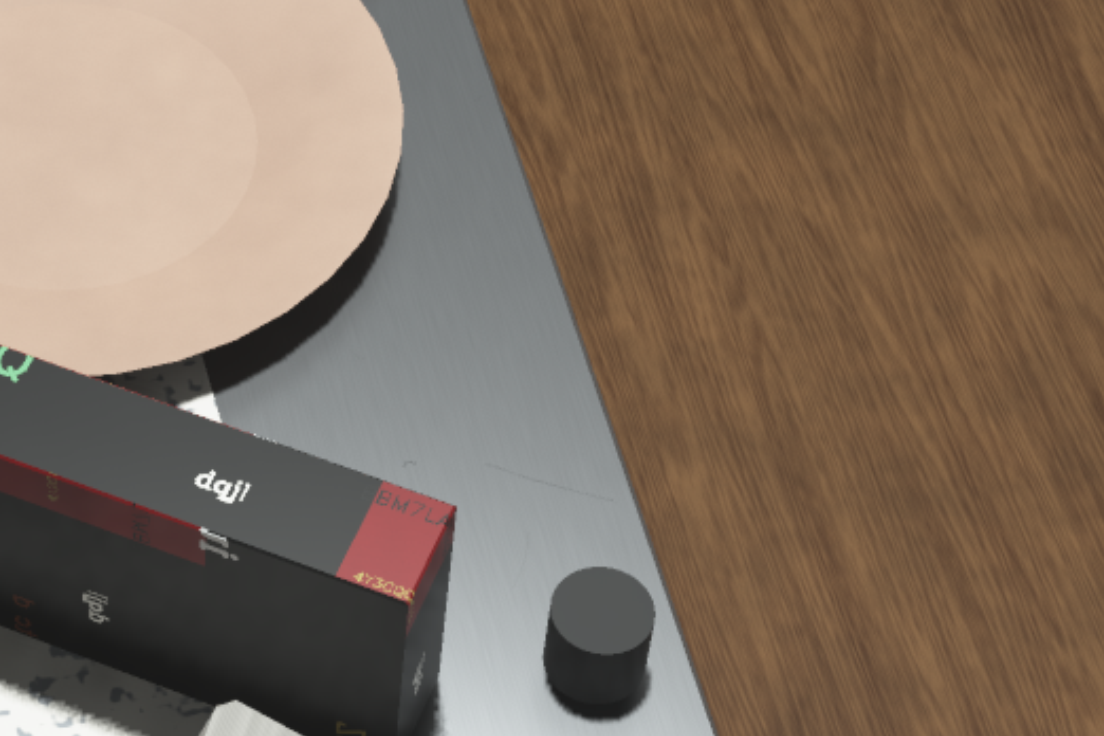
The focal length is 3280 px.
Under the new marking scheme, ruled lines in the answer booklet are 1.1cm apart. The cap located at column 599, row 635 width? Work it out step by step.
Distance ≈ 98.2 cm
Endpoints: (549, 628), (649, 642)
Size in the image = √((649 - 549)² + (642 - 628)²) = 101 px
Actual size = distance × size in the image / focal length = 98.2 × 101 / 3280 = 3.0 cm
